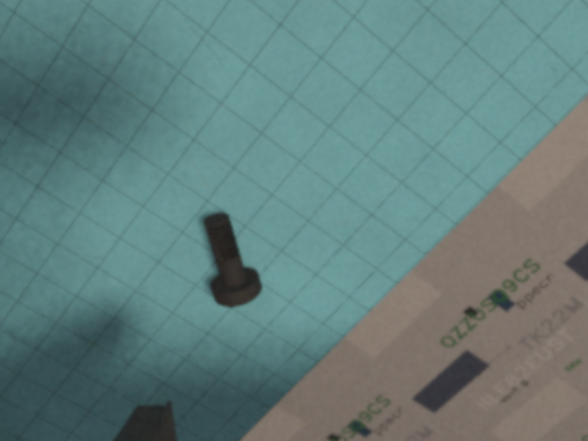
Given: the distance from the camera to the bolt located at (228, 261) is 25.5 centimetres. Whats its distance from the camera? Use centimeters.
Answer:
25.5
